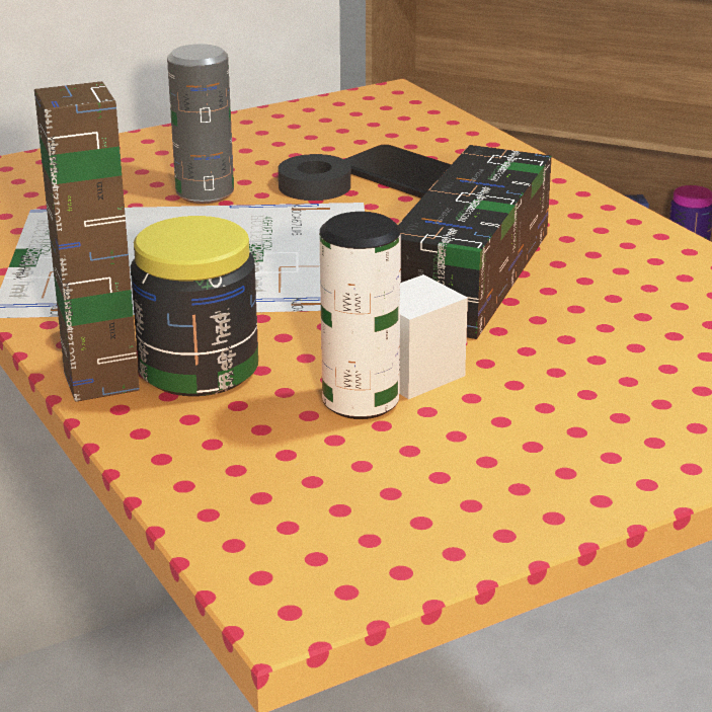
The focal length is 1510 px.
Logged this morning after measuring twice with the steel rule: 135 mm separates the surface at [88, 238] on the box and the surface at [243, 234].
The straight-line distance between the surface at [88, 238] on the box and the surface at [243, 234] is 135 mm.
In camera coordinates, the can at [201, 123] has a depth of 1625 mm.
